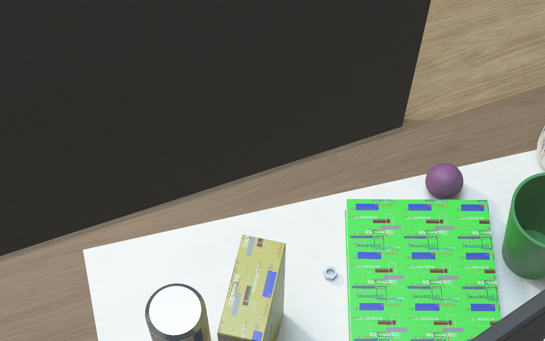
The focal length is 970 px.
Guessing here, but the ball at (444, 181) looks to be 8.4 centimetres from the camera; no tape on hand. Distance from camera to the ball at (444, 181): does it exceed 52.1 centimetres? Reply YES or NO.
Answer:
YES
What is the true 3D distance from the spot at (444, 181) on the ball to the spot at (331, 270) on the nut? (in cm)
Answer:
14.9 centimetres
